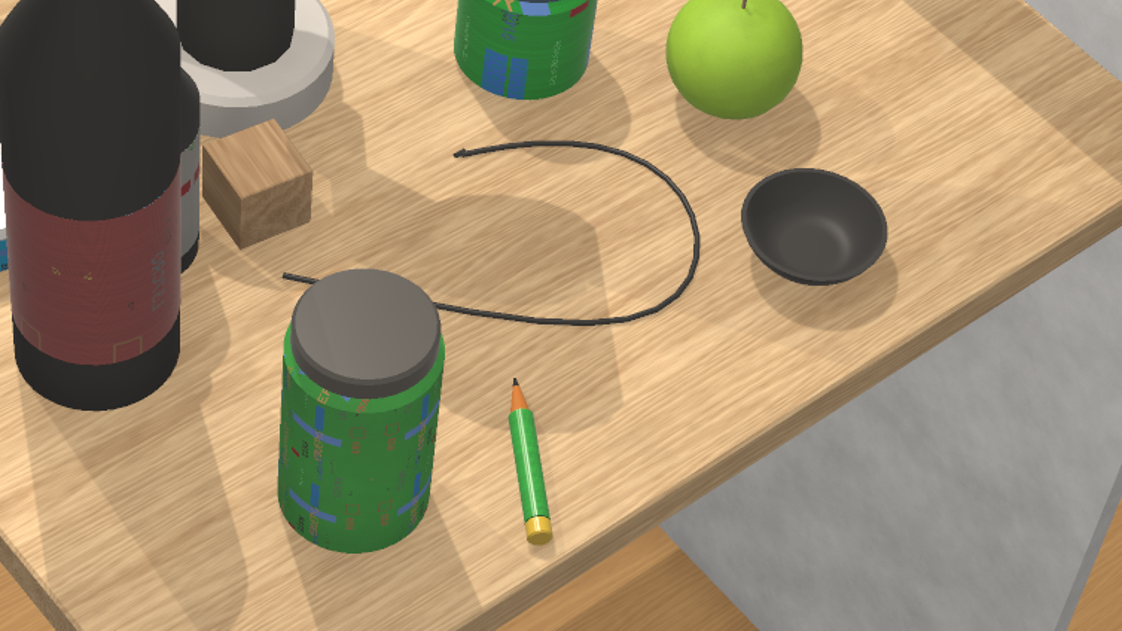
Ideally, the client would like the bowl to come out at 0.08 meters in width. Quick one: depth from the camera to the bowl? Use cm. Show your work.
Physical size ~ 8.3 cm
Edges: (743, 226), (886, 226)
Apparent size = 886 - 743 = 143 px
Focal length ~ 2900 px
Distance = focal length * physical size / apparent size = 2900 * 8.3 / 143 = 168.3 cm
